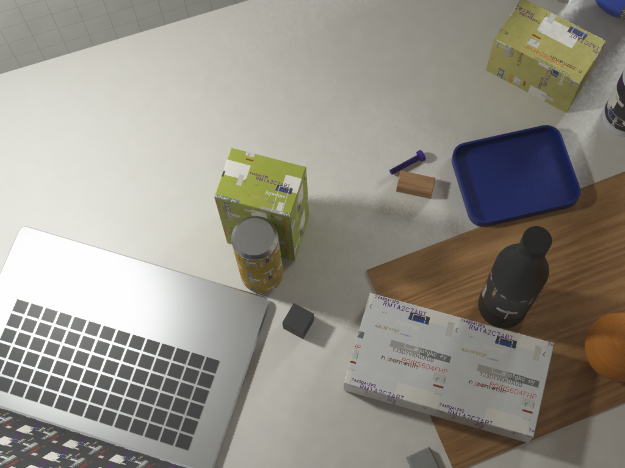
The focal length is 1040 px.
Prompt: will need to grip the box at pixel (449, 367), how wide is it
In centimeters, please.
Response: About 11.9 cm.

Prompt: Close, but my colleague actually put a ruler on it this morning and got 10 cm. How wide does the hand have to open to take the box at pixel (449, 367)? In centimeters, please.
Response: 10 cm.

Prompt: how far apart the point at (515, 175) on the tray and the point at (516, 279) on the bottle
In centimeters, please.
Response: About 20.9 cm.

